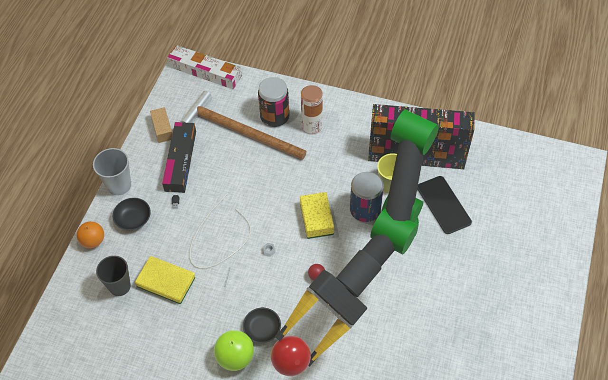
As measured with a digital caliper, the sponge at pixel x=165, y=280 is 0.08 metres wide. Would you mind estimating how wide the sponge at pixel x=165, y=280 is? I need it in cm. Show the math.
Actual size = 8.0 cm, as given
So the width is 8.0 cm.
